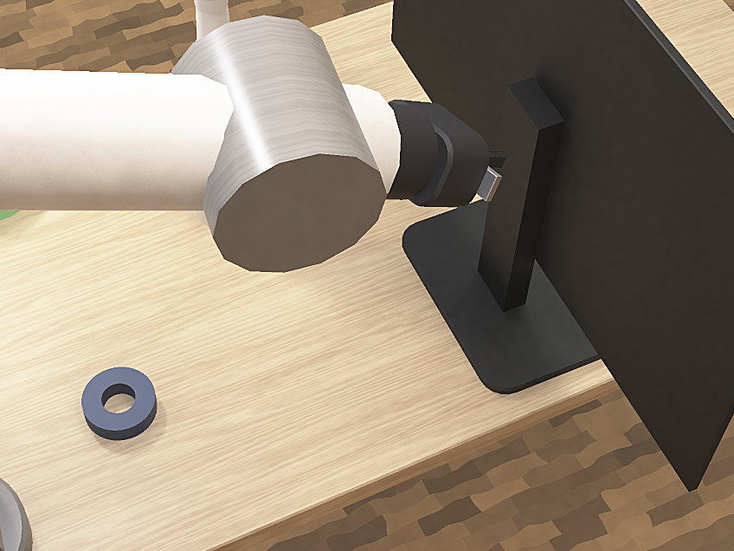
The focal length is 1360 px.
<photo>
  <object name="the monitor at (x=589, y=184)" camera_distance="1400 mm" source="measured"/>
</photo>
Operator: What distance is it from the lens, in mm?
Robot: 1400
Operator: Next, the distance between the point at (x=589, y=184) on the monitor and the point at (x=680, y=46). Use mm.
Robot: 638
